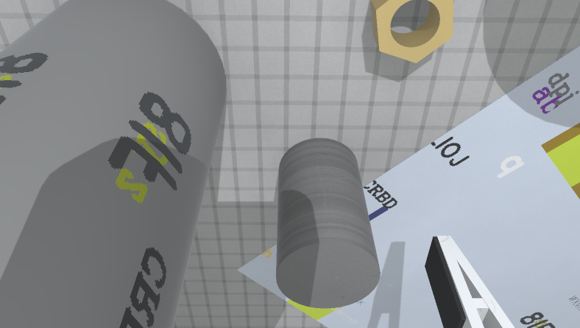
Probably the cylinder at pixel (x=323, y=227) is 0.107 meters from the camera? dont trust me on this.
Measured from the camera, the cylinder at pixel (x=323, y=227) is 0.113 meters away.
